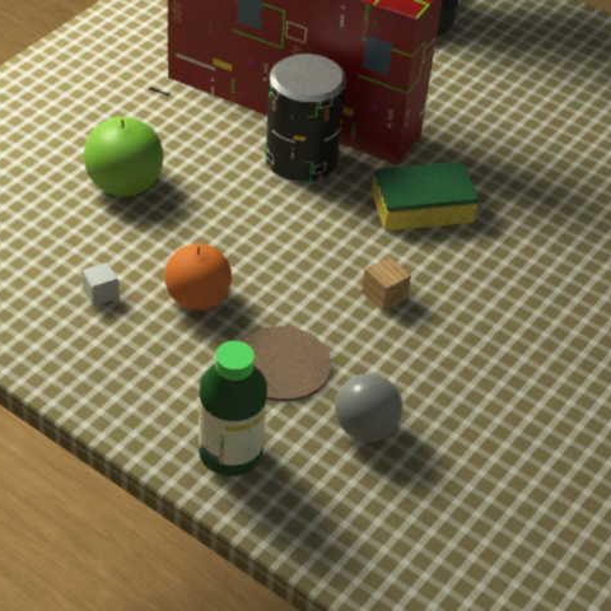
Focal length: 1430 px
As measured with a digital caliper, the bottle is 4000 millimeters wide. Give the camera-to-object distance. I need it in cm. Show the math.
4000 millimeters can't be right, so I'll go by the picture.
True size: about 5.3 cm
Edge pixels: (199, 408), (265, 408)
Size in pixels = 265 - 199 = 66 px
Depth = focal length * true size / size in pixels = 1430 * 5.3 / 66 = 114.8 cm
